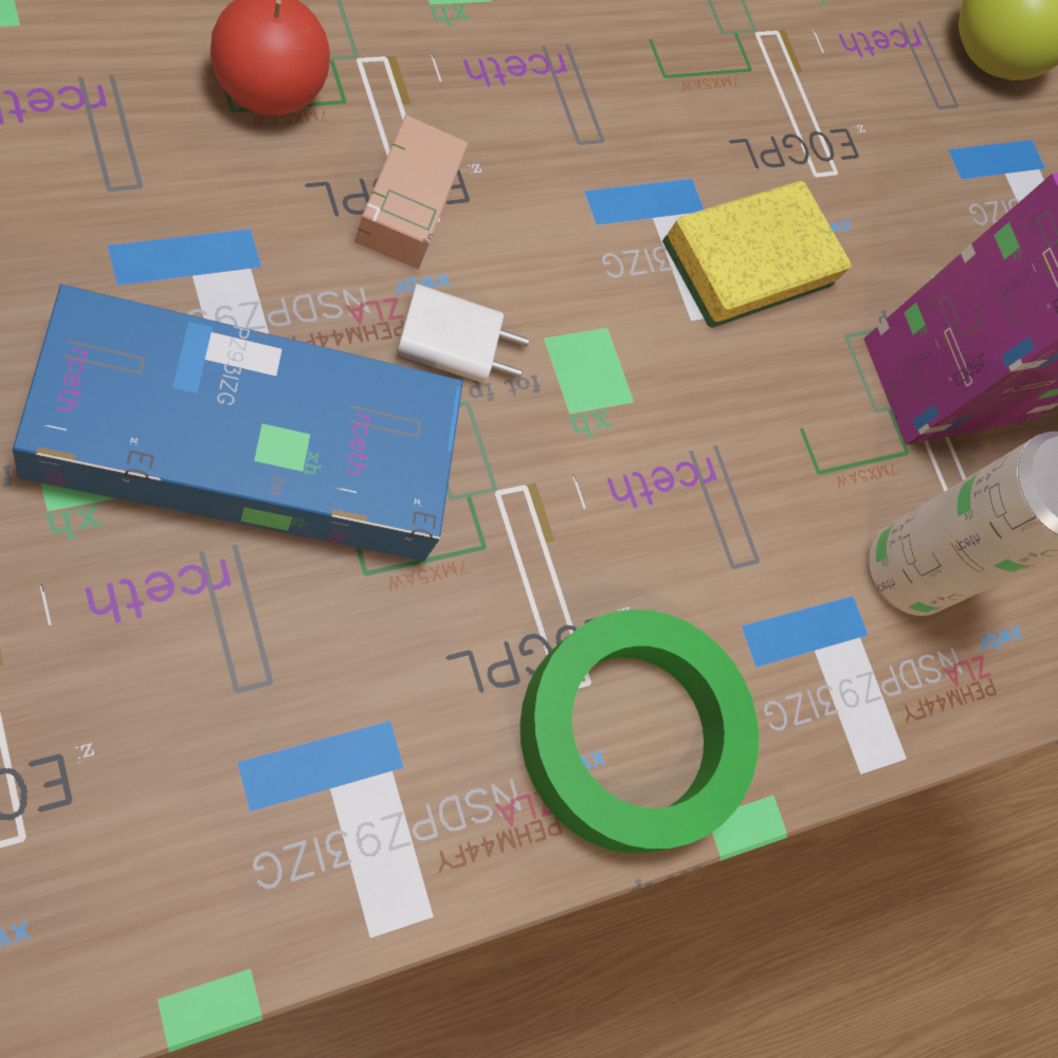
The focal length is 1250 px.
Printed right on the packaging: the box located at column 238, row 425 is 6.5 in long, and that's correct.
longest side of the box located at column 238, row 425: 6.5 in
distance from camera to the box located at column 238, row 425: 19.6 in
